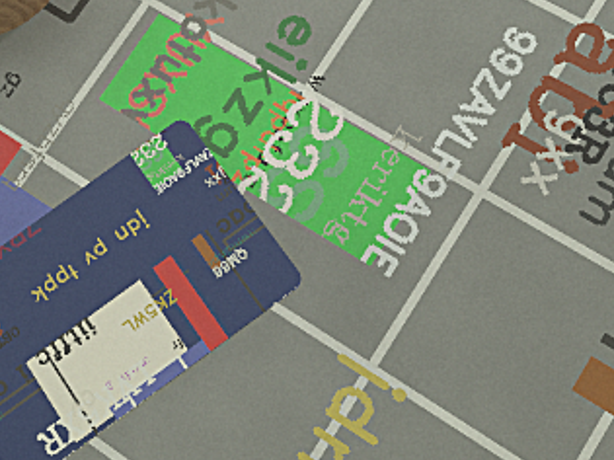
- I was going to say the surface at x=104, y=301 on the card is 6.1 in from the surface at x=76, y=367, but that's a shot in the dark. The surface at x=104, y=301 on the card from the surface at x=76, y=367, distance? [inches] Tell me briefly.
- Close to 0.7 in.
